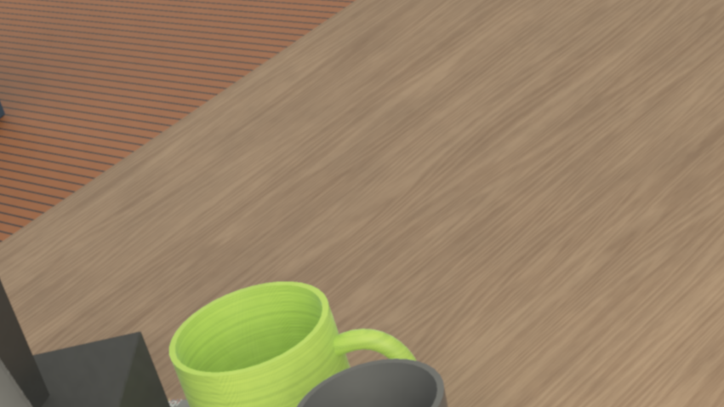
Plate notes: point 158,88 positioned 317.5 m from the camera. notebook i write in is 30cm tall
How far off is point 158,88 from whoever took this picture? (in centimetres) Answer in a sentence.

Roughly 317.5cm. The 317.5 m figure must have the wrong number or unit.

